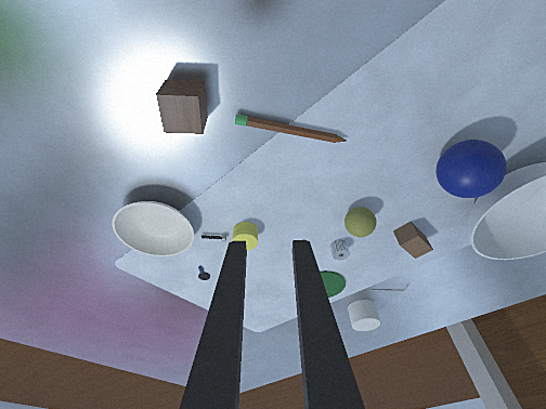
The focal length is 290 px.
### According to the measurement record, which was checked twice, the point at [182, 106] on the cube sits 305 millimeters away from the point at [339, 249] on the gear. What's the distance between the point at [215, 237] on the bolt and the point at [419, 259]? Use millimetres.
Approximately 354 millimeters

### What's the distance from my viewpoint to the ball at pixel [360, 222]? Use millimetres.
Approximately 388 millimeters

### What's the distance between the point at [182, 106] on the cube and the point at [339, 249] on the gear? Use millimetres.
305 millimeters

